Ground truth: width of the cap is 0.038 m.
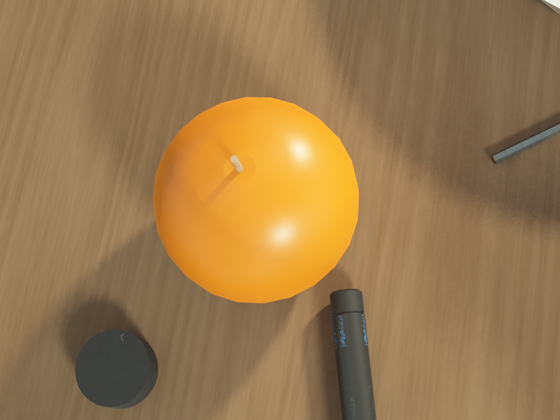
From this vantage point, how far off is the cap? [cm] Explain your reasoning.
Actual size = 3.8 cm (from the question)
Edges: (79, 351), (153, 388)
Size in the image = sqrt((153 - 79)^2 + (388 - 351)^2) = 83 px
Focal length ≈ 830 px
Distance = focal length * actual size / size in the image = 830 * 3.8 / 83 = 38.0 cm
